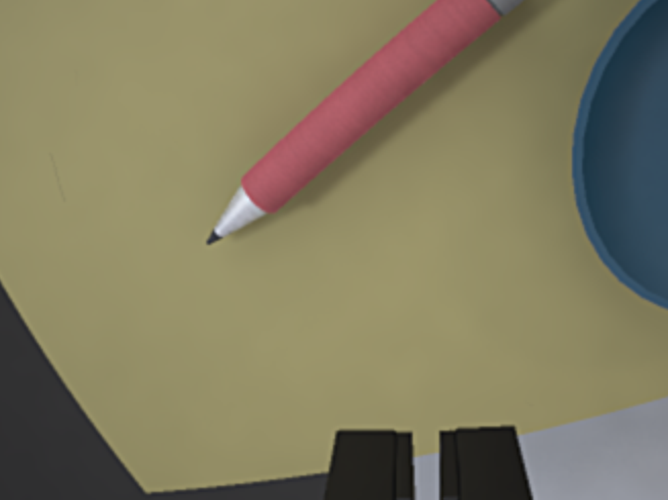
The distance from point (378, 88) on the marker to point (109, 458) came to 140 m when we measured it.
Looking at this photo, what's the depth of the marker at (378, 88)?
16.4 cm
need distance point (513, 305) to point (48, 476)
159.8 cm
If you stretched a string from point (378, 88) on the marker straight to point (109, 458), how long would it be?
That 140 m doesn't fit this picture. I'd estimate 143.2 cm.
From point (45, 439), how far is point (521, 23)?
152.9 cm
